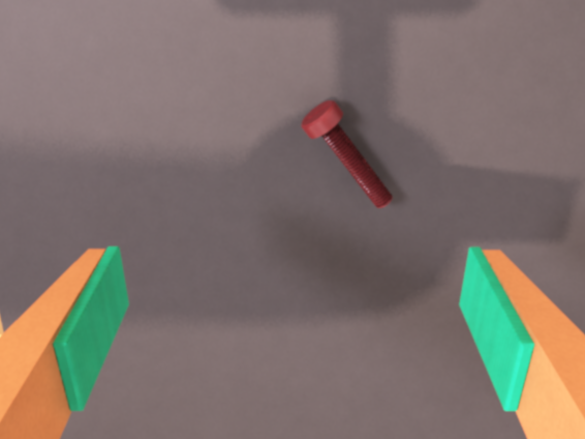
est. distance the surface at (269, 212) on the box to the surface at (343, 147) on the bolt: 1.3 in
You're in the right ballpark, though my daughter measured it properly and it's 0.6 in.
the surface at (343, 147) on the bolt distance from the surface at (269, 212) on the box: 0.6 in
